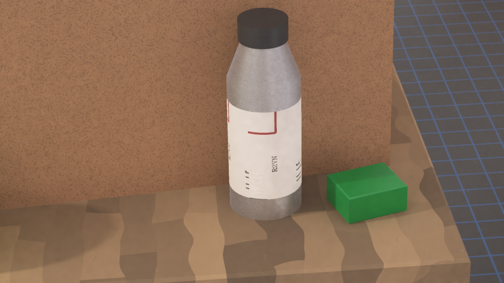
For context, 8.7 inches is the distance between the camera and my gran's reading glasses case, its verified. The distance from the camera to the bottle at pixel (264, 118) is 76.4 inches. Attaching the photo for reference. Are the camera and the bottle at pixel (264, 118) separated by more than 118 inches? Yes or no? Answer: no
